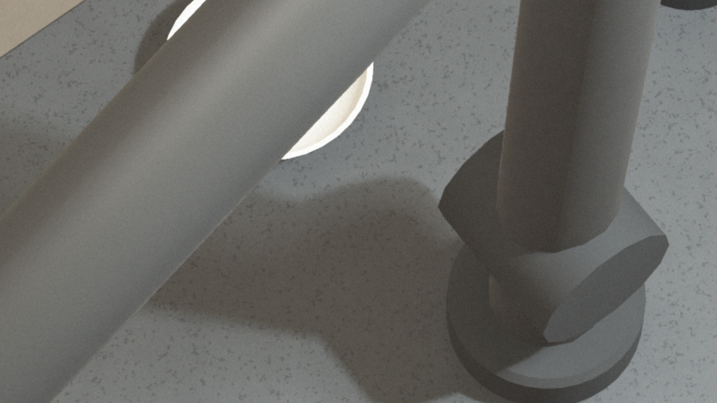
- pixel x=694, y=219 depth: 1.85 metres
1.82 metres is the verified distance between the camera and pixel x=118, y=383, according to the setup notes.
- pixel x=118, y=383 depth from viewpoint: 1.82 metres
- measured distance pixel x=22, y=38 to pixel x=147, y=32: 1.02 metres
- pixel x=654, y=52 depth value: 1.9 metres
